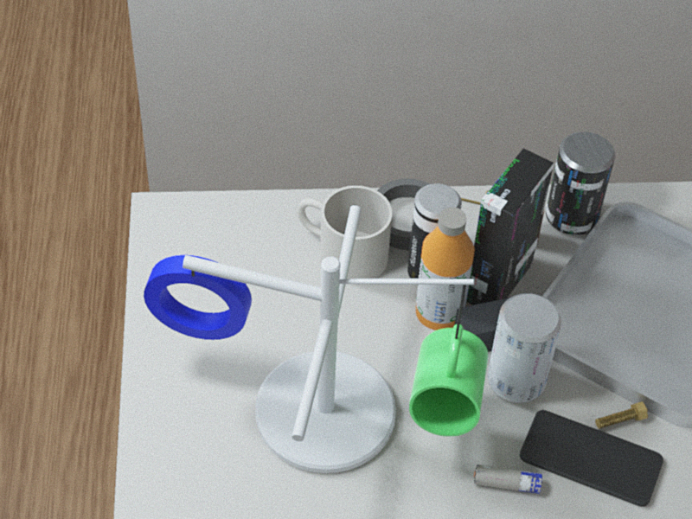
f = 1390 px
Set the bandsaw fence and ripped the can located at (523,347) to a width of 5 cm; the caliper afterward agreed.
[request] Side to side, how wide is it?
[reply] 5 cm
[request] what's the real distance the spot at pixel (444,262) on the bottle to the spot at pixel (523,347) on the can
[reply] approximately 10 cm
